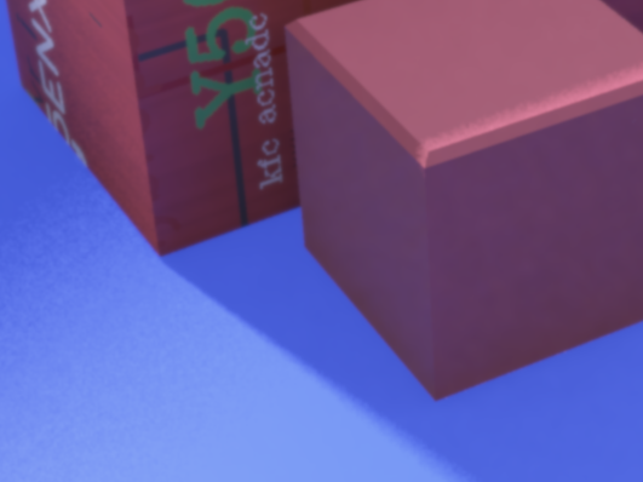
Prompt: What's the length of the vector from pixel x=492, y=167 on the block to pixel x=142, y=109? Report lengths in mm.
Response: 66

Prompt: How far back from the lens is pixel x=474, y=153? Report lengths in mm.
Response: 289

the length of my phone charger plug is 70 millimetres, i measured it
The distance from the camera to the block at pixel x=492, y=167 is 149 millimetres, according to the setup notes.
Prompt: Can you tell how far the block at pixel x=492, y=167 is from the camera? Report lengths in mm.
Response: 149

